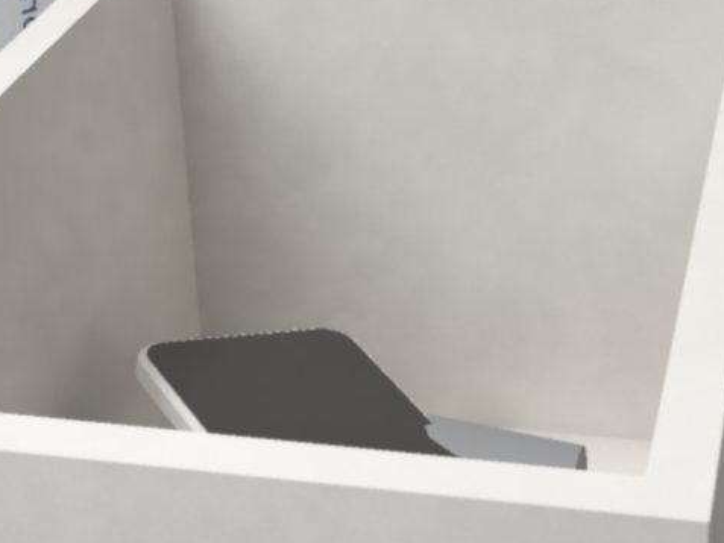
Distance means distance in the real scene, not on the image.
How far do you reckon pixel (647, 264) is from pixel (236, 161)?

Close to 13.7 centimeters.

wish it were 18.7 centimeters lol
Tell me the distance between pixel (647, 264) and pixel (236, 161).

Estimated: 13.7 centimeters.

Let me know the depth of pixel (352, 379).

It's roughly 55.7 centimeters from the lens.

